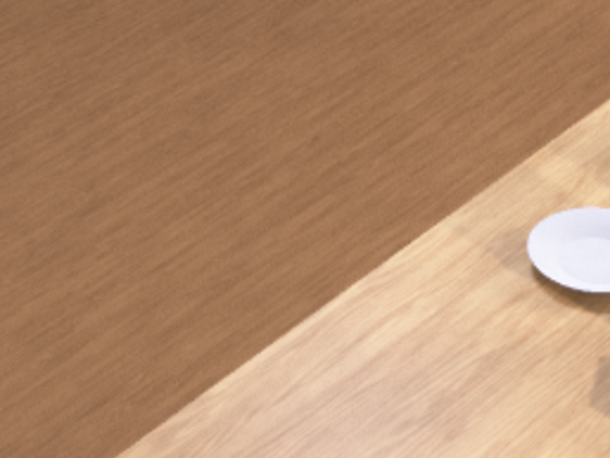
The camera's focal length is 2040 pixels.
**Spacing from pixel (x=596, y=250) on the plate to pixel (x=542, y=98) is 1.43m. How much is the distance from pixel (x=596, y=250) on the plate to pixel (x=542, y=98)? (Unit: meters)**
1.43m

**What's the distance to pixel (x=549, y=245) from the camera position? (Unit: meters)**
1.59m

